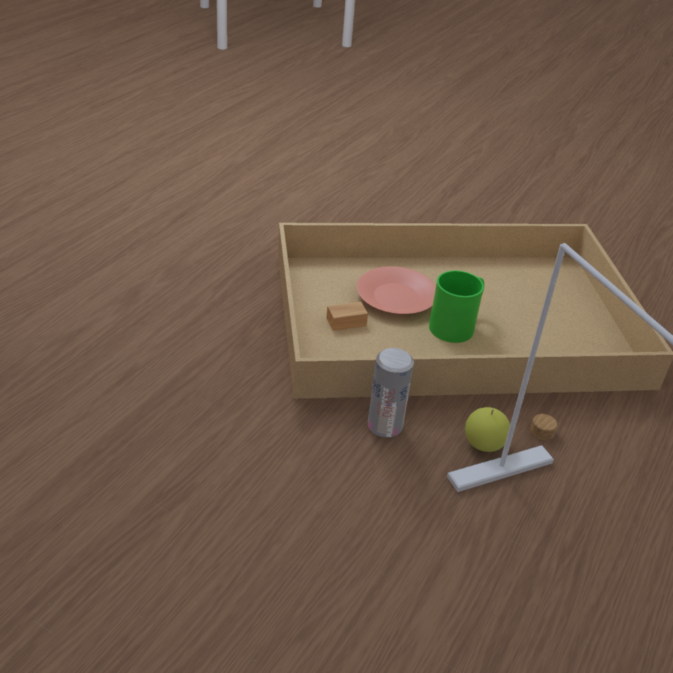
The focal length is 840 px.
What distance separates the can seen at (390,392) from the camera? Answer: 118.1cm.
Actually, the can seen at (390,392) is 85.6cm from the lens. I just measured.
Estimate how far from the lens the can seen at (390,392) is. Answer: 85.6cm.
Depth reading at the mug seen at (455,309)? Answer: 100.5cm.
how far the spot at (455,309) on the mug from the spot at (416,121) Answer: 66.5cm.
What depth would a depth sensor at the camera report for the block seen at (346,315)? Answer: 103cm.
